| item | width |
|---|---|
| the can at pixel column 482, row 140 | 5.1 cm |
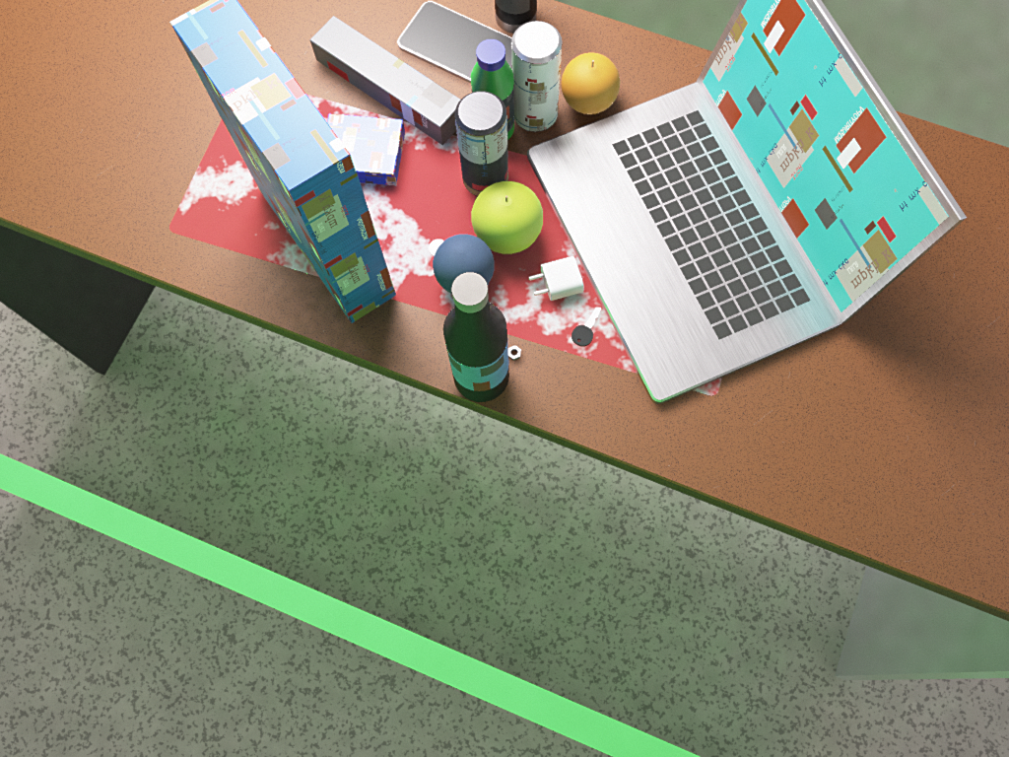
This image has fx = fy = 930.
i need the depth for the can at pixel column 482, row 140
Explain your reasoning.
Real size = 5.1 cm, as given
Endpoints: (458, 145), (507, 140)
Size in pixels = √((507 - 458)² + (145 - 140)²) = 49 px
Distance from the camera = focal length × real size / size in pixels = 930 × 5.1 / 49 = 96.8 cm
